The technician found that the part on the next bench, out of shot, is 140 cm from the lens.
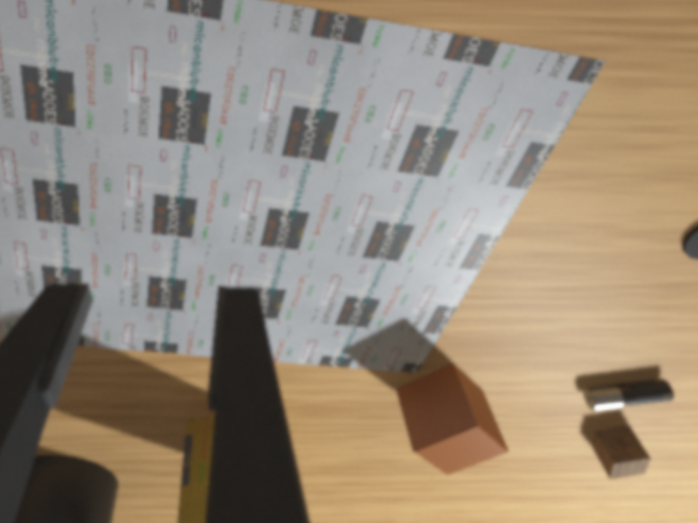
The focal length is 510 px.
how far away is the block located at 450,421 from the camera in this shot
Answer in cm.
32.6 cm
